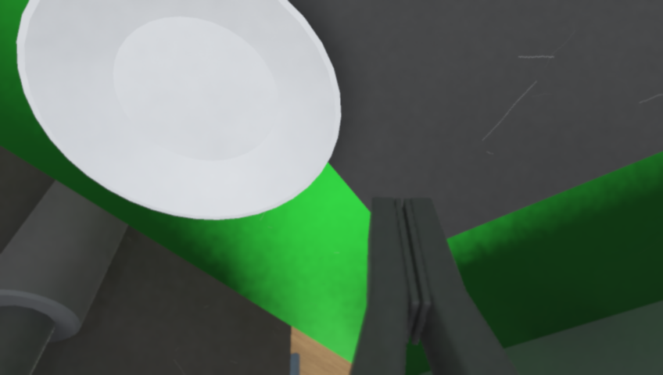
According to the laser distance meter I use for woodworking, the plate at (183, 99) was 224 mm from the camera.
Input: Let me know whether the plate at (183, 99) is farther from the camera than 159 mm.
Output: Yes.
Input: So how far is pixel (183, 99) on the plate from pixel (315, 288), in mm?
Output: 222 mm.
